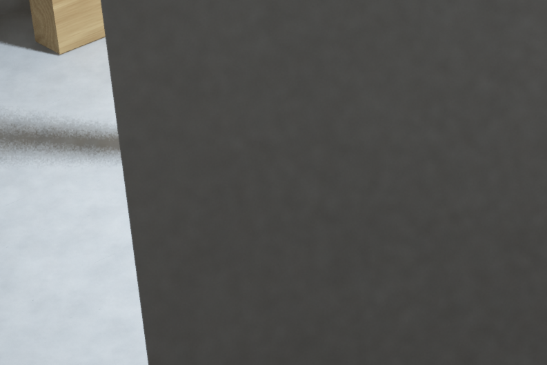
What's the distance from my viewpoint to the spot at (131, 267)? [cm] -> 281.3 cm.
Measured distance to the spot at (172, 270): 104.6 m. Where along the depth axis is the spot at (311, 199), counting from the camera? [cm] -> 102.9 cm.
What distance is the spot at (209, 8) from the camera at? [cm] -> 97 cm.
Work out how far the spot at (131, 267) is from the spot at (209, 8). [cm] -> 186.5 cm.
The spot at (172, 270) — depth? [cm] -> It looks closer to 104.6 cm, so I'd double-check that 104.6 m.
